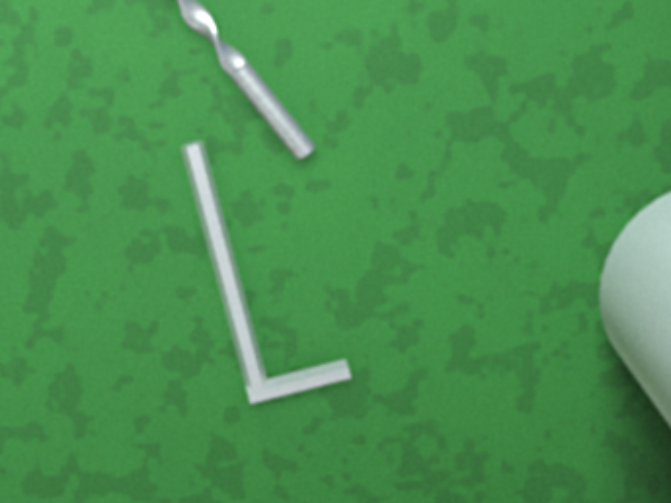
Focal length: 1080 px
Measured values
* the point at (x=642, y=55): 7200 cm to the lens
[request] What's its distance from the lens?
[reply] That 7200 cm doesn't fit this picture. I'd estimate 27.2 cm.
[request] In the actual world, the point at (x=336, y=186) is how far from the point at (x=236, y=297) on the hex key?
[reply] Close to 3.6 cm.
